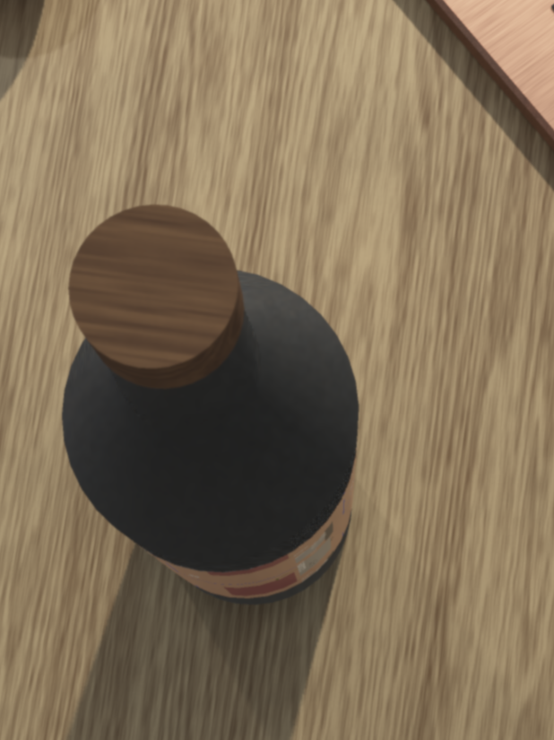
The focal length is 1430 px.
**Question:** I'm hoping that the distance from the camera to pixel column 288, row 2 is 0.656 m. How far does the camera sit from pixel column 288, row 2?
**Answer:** 0.591 m

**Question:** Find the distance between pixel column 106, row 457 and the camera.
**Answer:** 0.338 m

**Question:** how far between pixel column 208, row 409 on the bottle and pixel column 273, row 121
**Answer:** 0.309 m

